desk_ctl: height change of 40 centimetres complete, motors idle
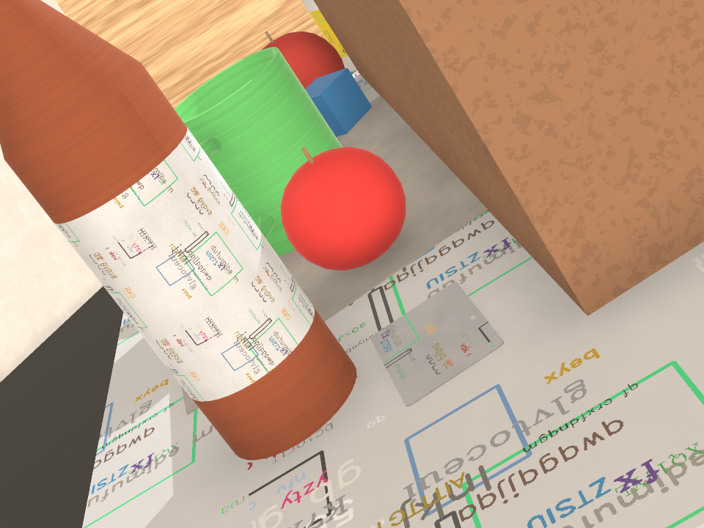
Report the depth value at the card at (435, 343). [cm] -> 57.6cm
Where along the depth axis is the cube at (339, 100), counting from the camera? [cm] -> 94.1cm
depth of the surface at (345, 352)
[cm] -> 60.5cm
